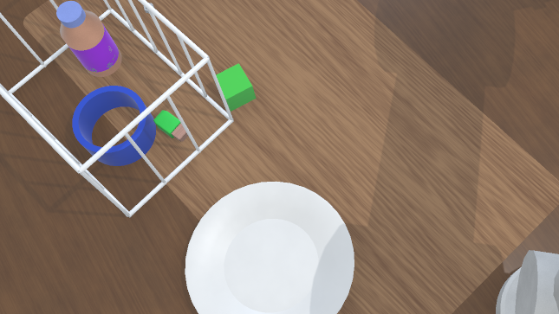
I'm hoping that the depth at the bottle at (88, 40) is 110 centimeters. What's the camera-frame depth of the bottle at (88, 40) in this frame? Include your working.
Real span ≈ 4.8 cm
Edge pixels: (72, 50), (103, 26)
Span in pixels = √((103 − 72)² + (50 − 26)²) = 39 px
Focal length ≈ 700 px
Depth = focal length × real span / span in pixels = 700 × 4.8 / 39 = 86.2 cm
